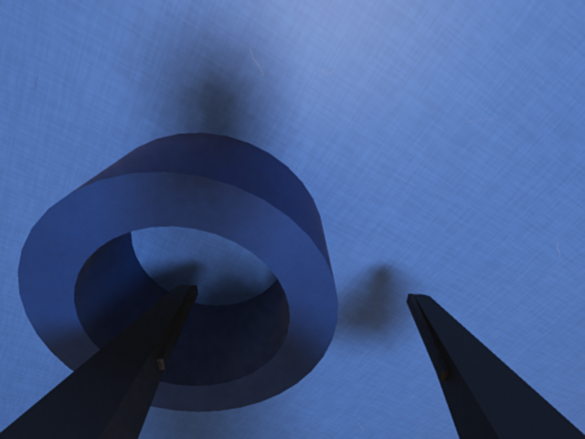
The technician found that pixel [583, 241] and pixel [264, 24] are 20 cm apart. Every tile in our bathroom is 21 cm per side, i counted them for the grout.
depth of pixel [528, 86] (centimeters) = 14
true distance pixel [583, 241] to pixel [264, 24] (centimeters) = 20
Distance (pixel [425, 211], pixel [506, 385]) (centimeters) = 9
